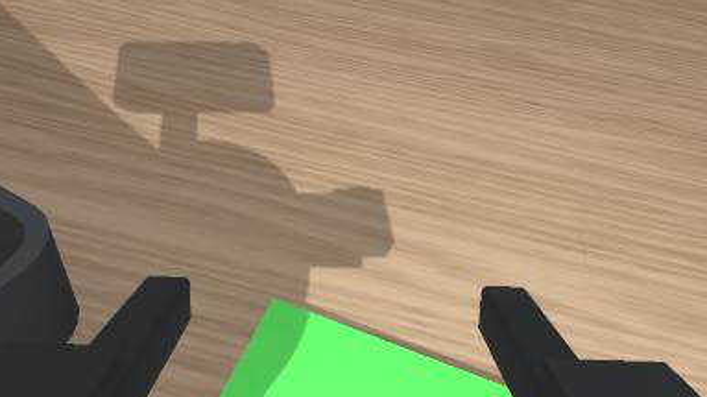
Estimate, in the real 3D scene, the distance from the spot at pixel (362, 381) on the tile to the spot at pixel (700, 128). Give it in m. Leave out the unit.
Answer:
0.316
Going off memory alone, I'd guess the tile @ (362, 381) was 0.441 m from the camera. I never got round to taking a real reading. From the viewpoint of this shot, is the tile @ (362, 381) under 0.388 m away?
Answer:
Yes.
